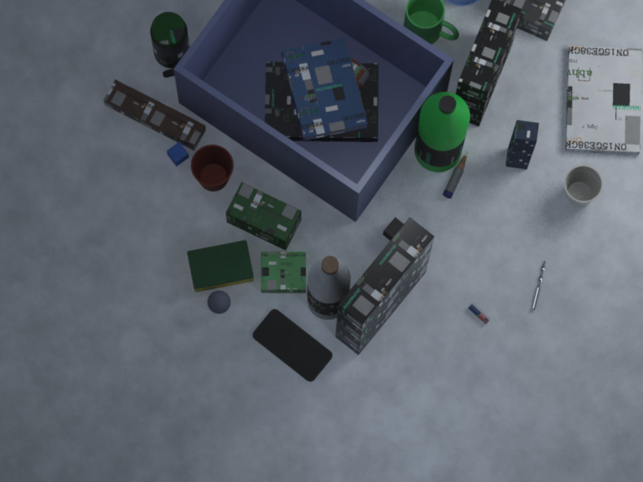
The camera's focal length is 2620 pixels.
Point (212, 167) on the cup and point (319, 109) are 0.25 metres apart.
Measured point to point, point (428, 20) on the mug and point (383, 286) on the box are 0.65 metres apart.
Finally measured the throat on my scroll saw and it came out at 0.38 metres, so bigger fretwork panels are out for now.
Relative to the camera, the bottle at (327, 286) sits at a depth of 4.58 metres.
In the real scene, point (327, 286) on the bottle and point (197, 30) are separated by 0.63 metres, point to point.
